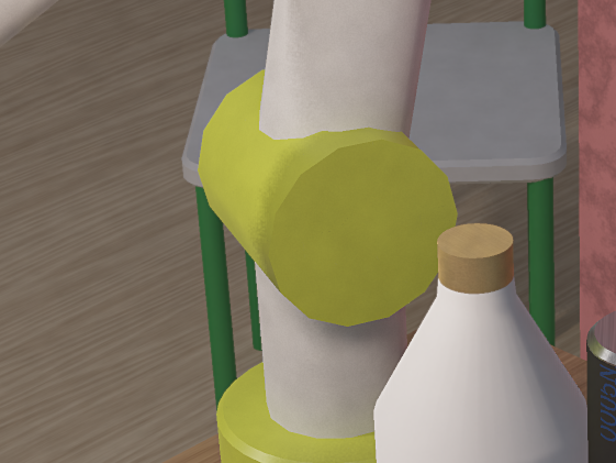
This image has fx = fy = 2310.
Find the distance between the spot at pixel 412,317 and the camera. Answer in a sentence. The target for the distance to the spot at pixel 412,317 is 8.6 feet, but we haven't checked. The depth is 10.6 feet.
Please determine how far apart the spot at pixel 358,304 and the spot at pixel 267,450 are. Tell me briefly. Estimated: 0.4 feet.
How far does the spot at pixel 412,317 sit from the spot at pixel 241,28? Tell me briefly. ~1.7 feet
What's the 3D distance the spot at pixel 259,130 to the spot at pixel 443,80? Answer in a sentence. They're about 5.1 feet apart.
